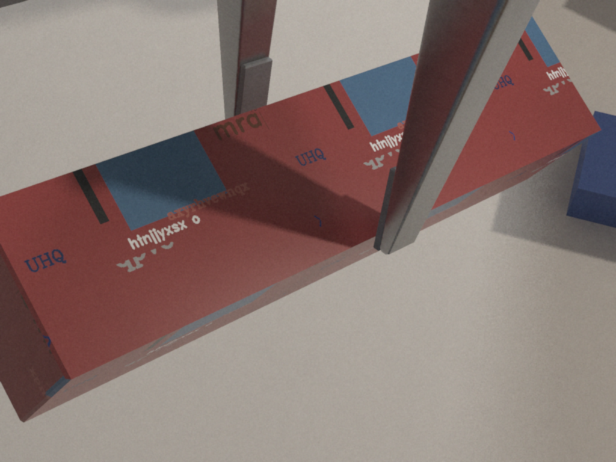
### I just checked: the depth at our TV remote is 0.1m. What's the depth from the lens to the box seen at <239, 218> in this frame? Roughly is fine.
Roughly 0.28m.

